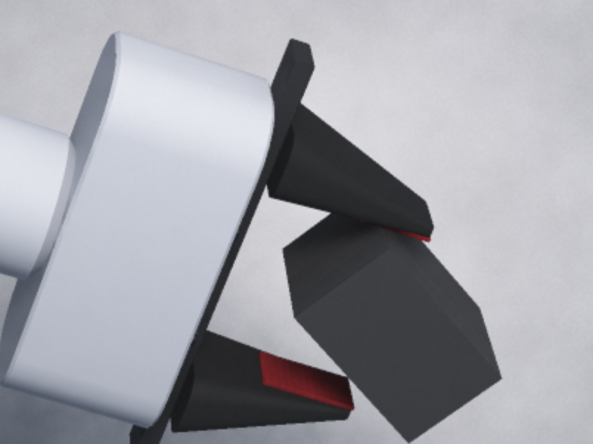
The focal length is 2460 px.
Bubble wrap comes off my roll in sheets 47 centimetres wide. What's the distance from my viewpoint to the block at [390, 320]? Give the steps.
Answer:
Actual span ≈ 6.6 cm
Edges: (312, 227), (465, 403)
Apparent span = √((465 − 312)² + (403 − 227)²) = 233 px
Distance from the camera = focal length × actual span ÷ apparent span = 2460 × 6.6 ÷ 233 = 69.7 cm
